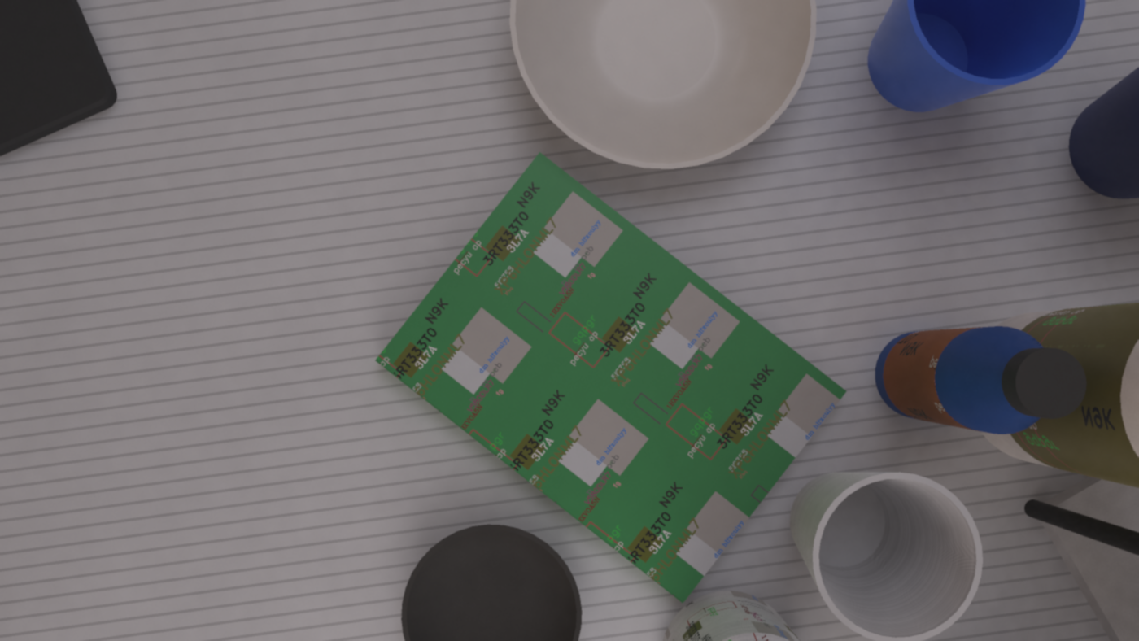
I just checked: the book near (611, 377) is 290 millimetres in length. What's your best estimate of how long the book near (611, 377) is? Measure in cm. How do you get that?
Physical size = 29.0 cm (given)
Answer: 29.0 cm
